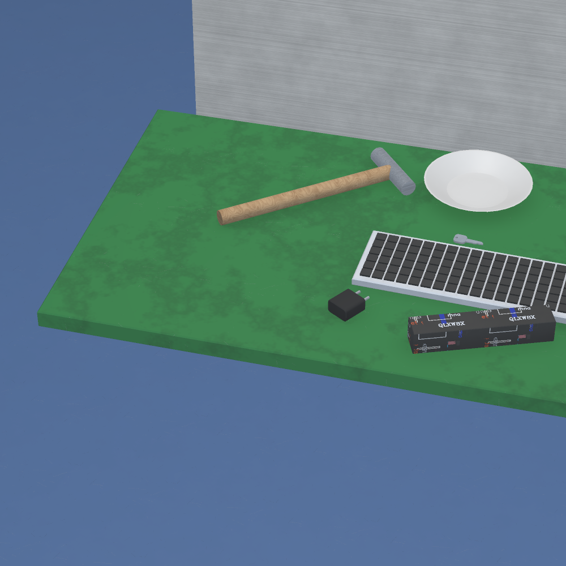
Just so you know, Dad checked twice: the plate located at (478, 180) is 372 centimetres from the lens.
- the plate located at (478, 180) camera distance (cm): 372
